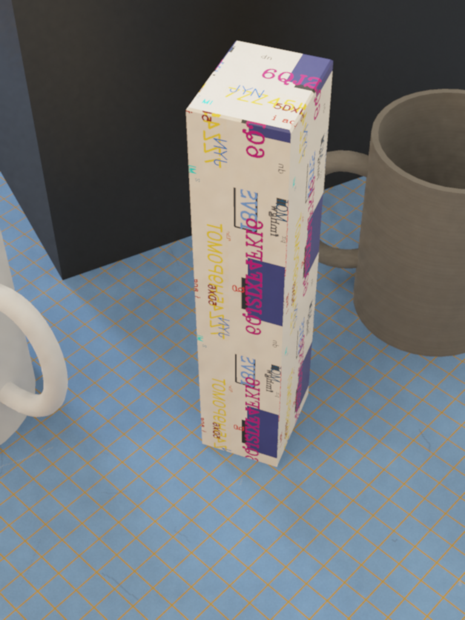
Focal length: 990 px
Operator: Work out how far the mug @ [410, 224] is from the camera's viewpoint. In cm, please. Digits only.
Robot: 44
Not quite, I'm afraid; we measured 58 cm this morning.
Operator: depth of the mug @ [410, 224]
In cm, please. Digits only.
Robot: 58
